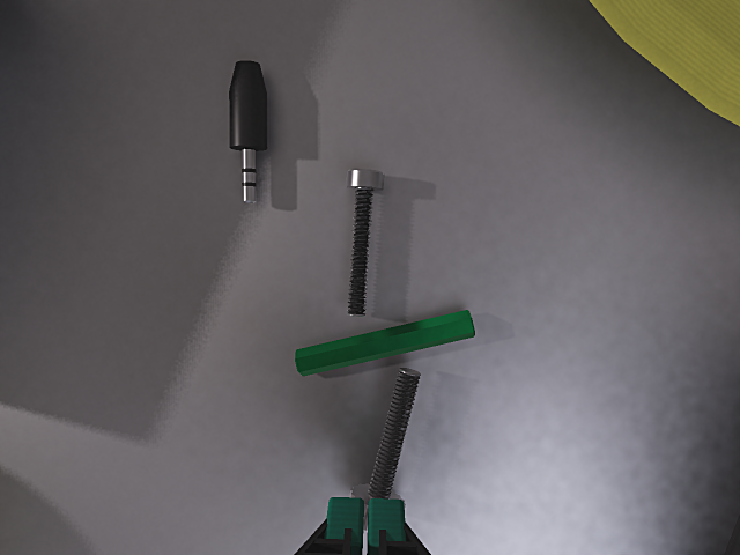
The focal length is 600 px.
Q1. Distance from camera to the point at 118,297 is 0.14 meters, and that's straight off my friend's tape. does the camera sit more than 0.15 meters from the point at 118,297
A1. no

